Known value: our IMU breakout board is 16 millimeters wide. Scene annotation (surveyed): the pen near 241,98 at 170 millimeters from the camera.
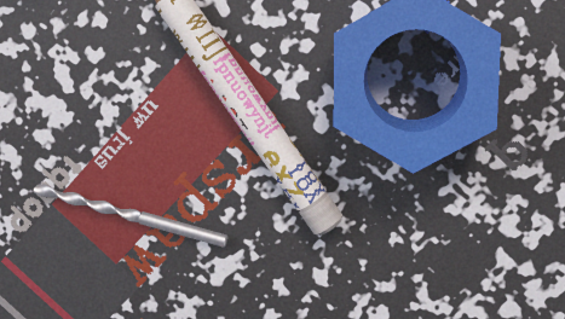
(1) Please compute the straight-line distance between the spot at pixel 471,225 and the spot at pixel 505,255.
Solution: 11 millimeters
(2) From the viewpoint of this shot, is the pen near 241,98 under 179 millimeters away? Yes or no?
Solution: yes
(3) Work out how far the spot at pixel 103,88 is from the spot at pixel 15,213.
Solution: 41 millimeters
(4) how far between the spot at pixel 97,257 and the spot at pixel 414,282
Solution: 80 millimeters
